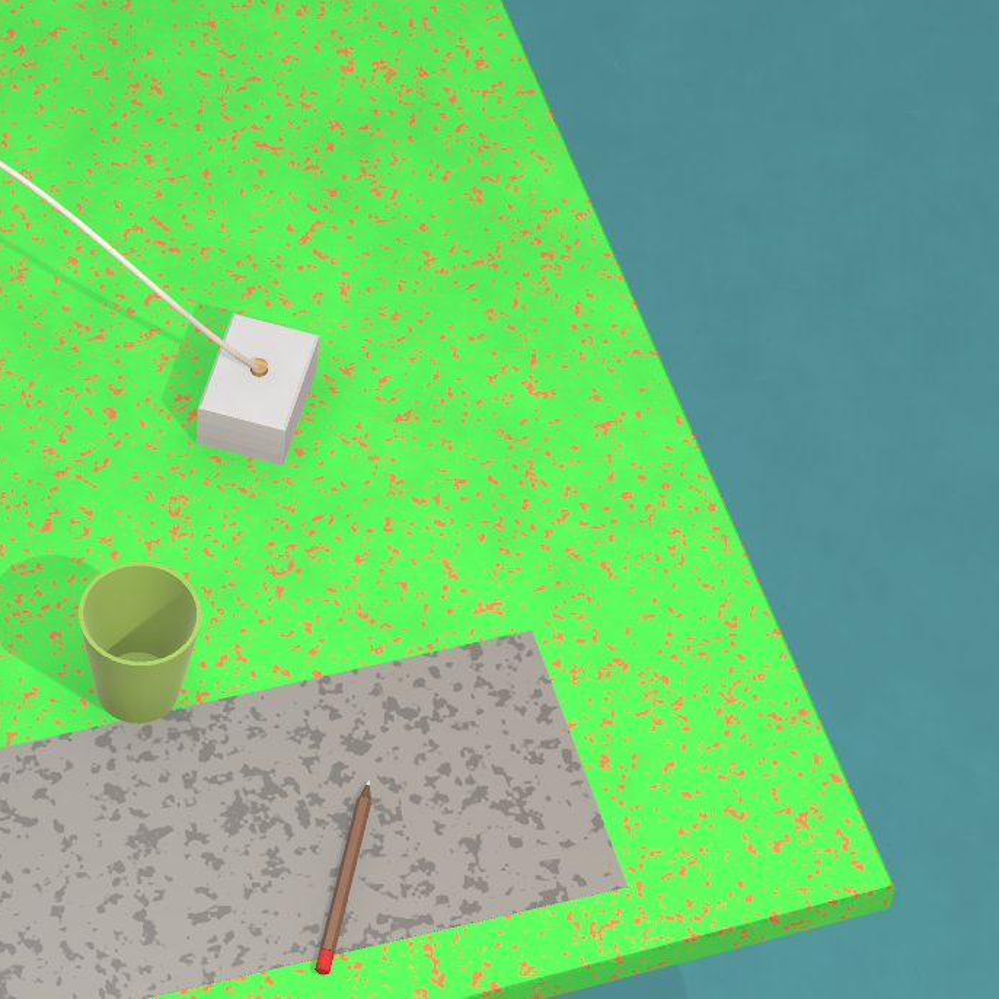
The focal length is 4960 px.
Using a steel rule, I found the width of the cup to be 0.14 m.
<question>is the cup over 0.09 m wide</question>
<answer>Yes</answer>
